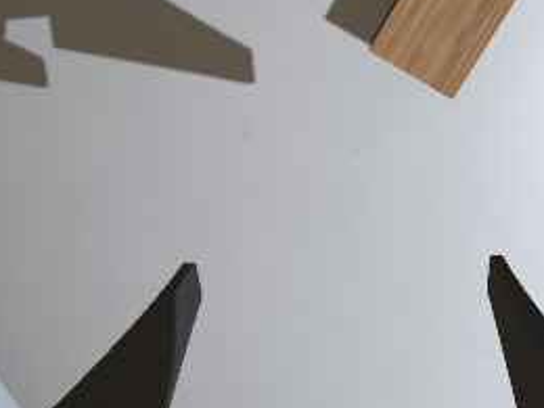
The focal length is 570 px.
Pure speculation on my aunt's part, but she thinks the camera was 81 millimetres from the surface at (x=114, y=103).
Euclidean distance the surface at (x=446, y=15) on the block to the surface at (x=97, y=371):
198 millimetres.
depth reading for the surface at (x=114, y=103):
316 millimetres.
